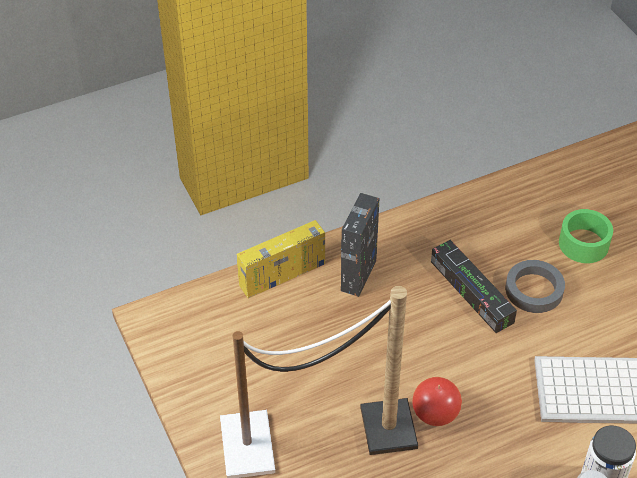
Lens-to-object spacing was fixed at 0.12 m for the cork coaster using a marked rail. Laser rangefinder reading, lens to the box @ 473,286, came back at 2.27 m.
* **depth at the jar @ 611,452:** 1.93 m
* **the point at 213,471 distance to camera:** 2.07 m
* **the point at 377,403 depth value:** 2.14 m
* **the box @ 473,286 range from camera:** 2.27 m
